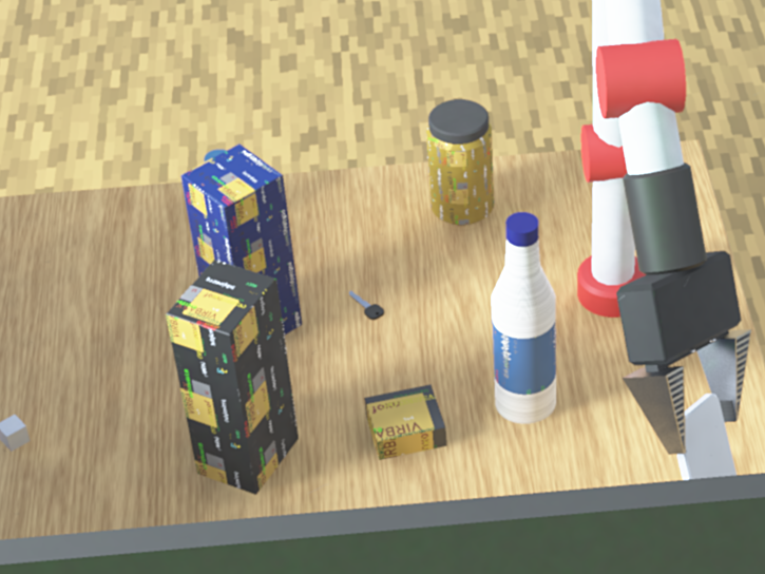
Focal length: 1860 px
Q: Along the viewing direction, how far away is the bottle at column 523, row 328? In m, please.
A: 1.73 m
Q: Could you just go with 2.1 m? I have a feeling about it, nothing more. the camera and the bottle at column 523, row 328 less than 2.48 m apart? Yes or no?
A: Yes
